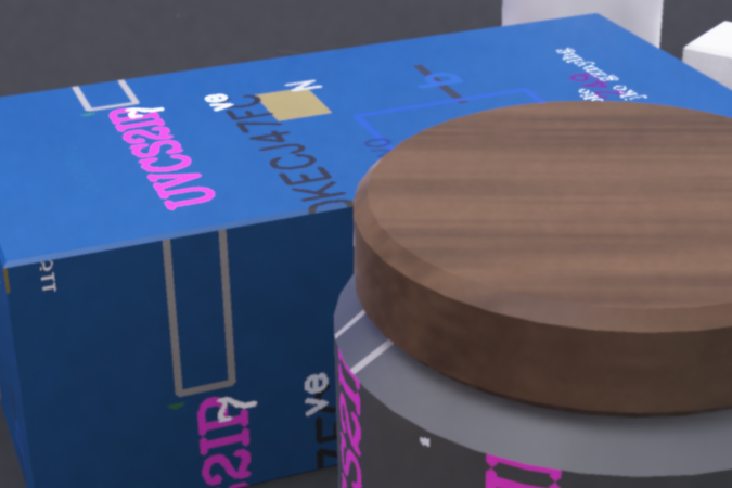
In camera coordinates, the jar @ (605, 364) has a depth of 17.3 cm.
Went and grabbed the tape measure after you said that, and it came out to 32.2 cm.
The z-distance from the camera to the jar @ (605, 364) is 32.2 cm.
